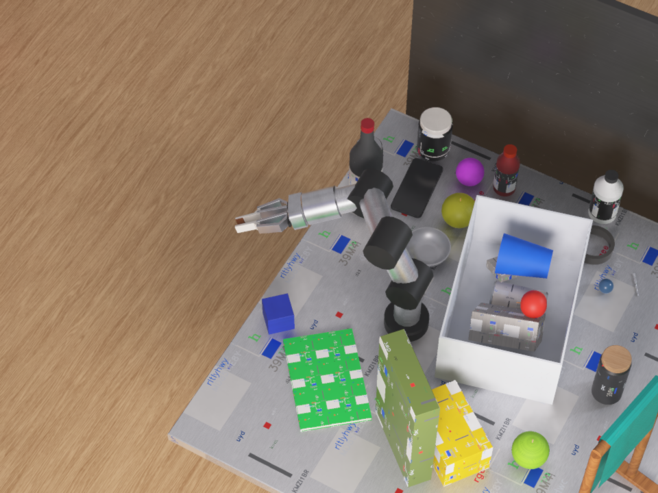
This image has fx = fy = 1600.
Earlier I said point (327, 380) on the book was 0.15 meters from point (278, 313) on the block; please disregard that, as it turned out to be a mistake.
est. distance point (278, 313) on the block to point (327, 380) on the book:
0.18 meters.
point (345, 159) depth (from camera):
4.64 meters.
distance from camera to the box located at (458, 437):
3.29 meters.
